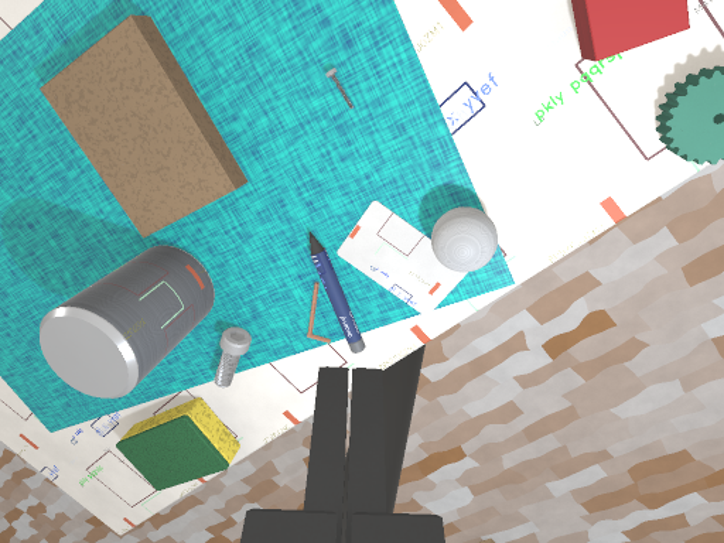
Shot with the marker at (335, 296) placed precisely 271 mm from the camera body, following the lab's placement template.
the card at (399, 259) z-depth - 261 mm
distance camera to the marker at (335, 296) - 271 mm
